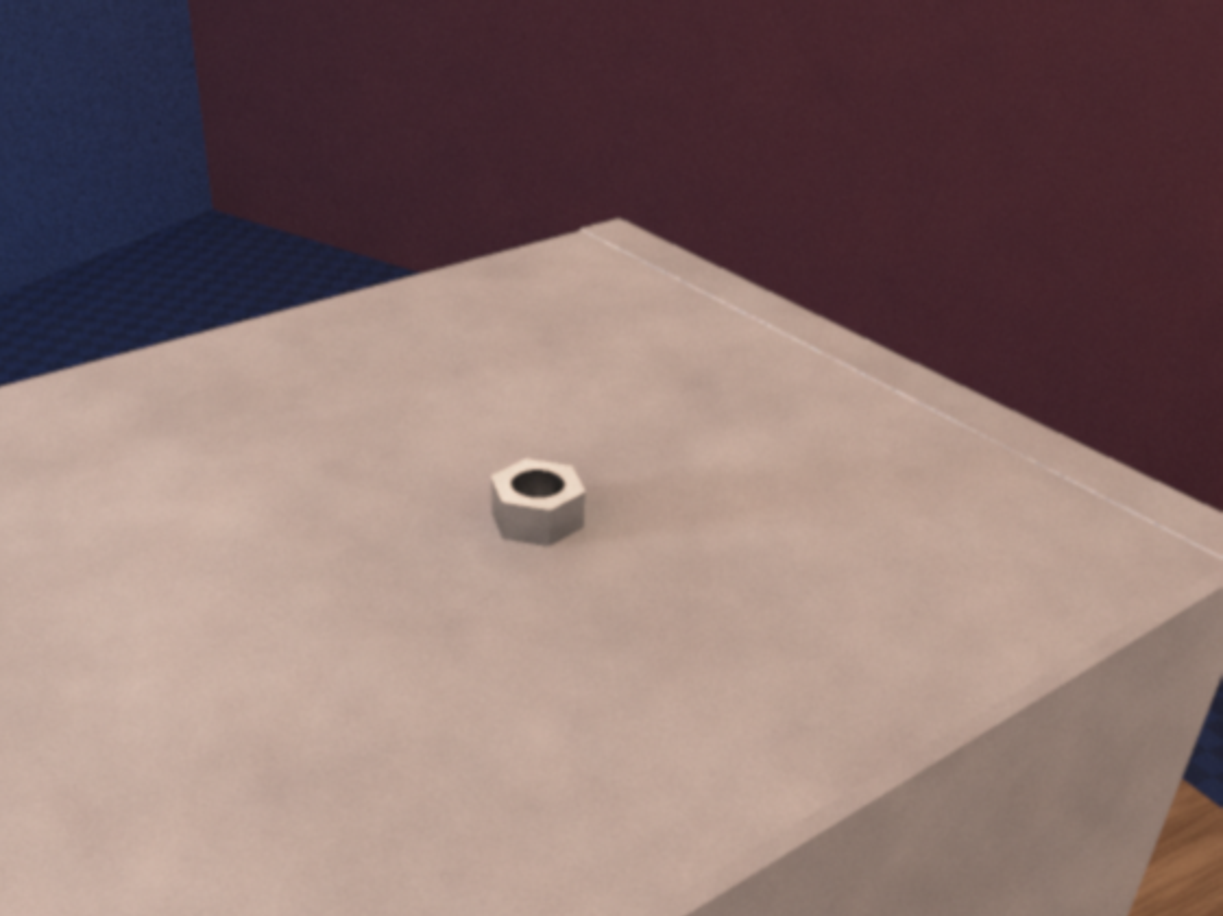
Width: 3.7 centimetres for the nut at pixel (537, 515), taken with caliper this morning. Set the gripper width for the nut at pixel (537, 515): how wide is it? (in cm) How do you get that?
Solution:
True span ≈ 3.7 cm (given)
Answer: 3.7 cm
